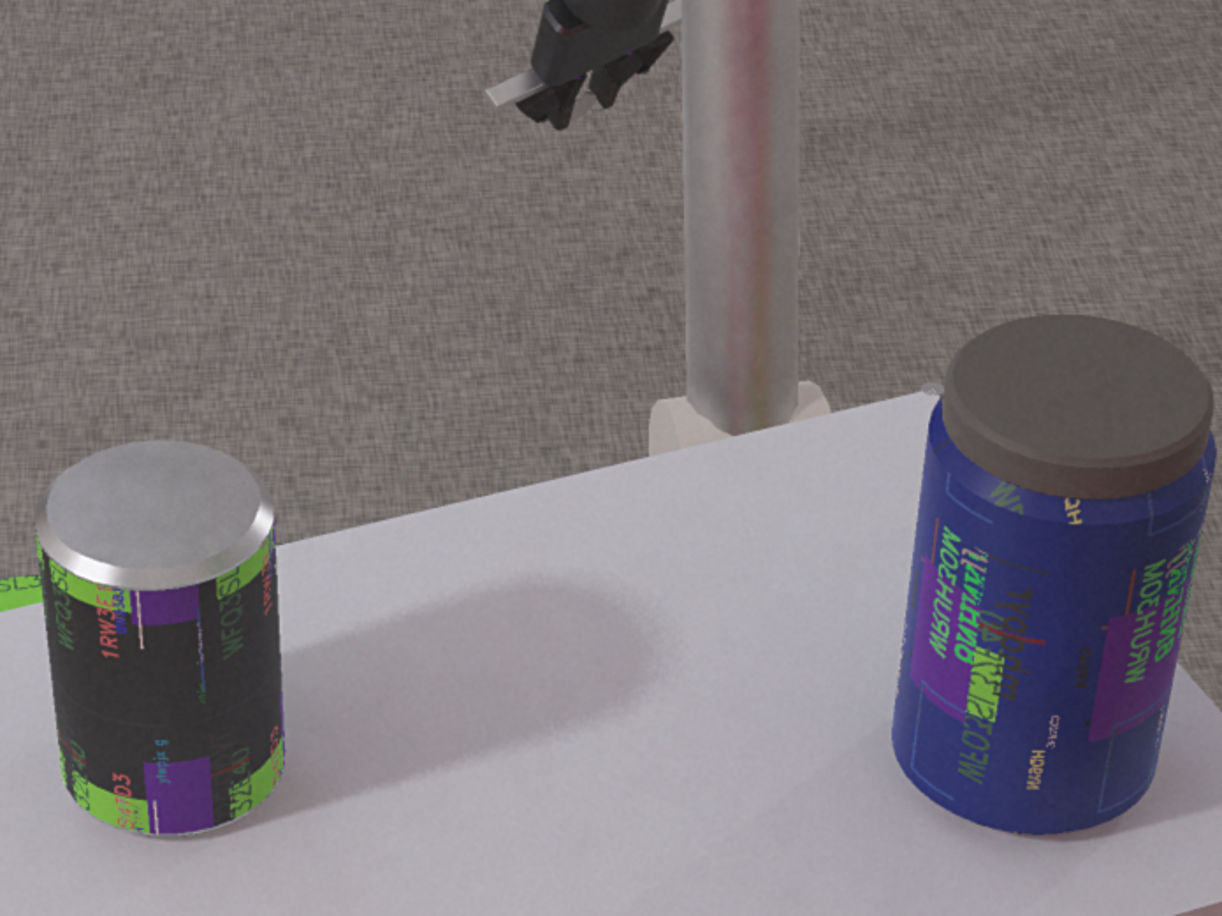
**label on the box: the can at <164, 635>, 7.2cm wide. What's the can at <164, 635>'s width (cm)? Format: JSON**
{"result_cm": 7.2}

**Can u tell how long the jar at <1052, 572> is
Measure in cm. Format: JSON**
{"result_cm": 16.3}

